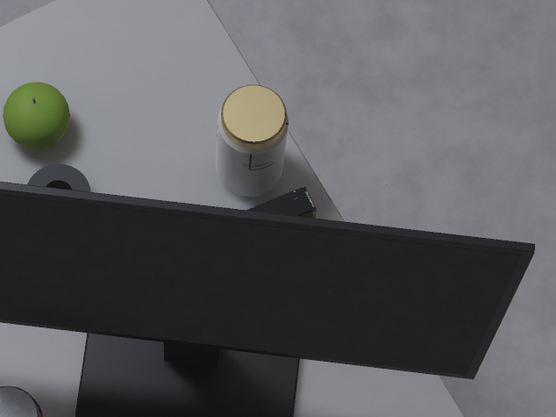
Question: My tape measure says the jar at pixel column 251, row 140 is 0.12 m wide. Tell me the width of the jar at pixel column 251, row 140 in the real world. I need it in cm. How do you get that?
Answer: Physical size = 12.0 cm, as given
No estimate is needed, so the answer is 12.0 cm.
